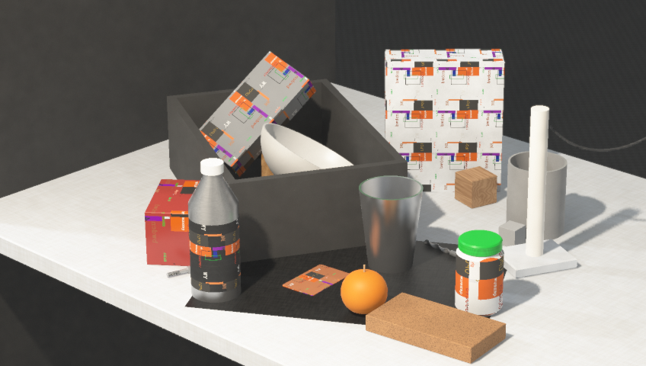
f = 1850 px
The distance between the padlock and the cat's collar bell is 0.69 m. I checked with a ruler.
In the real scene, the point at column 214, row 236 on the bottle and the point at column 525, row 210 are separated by 0.48 m, point to point.
